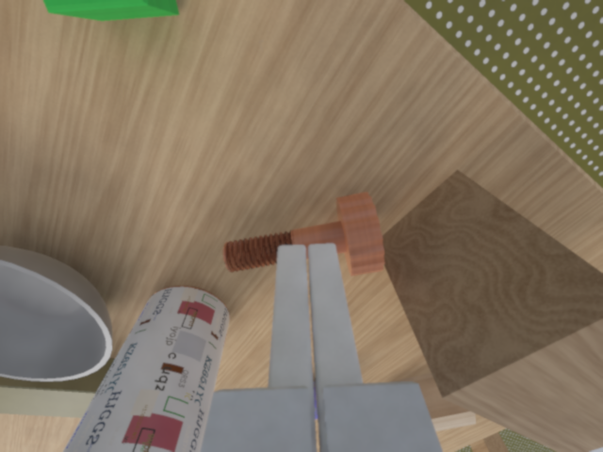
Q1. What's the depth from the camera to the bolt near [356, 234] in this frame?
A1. 4.5 in.

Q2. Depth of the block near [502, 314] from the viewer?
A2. 3.4 in.

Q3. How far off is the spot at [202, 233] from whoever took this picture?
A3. 5.9 in.

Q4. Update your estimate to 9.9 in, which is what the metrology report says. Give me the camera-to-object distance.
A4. 9.9 in.

